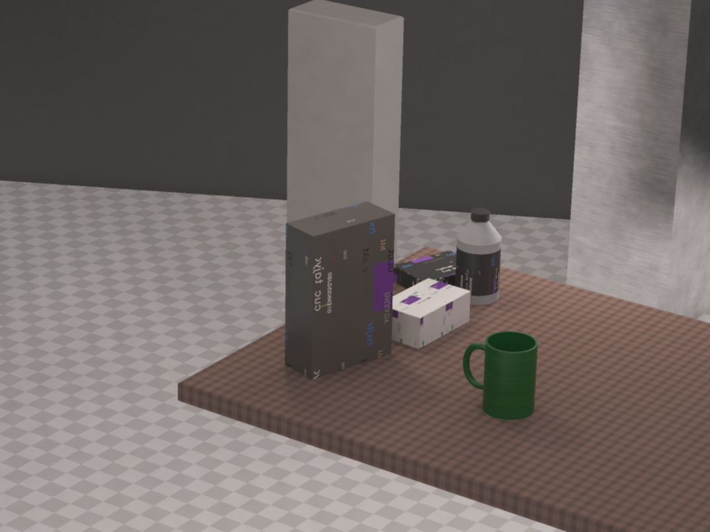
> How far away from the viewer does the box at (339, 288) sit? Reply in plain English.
309 cm, roughly.
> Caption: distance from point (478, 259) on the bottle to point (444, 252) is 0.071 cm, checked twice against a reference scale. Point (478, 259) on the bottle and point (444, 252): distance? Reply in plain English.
I think there's been a mix-up: it looks like 16 cm, not 0.071 cm.
